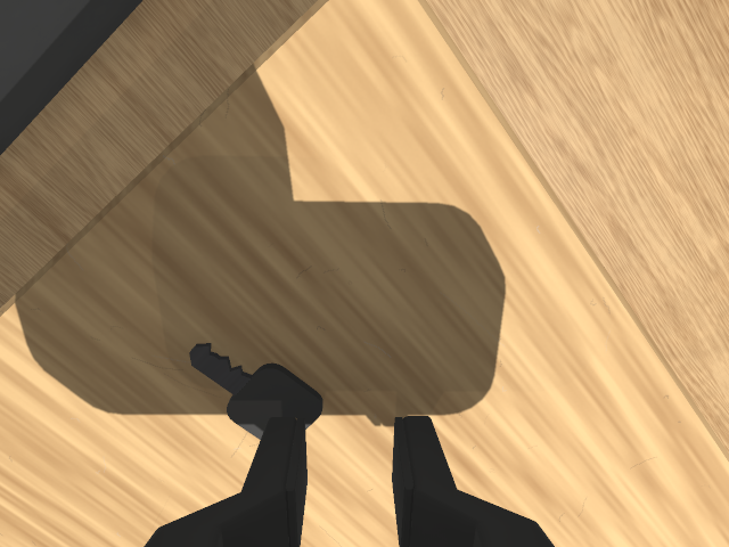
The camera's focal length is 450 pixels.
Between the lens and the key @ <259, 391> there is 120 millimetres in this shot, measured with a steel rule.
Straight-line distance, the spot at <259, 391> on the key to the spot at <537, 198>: 86 millimetres.
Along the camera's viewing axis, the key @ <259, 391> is 120 millimetres out.
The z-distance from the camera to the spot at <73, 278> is 111 millimetres.
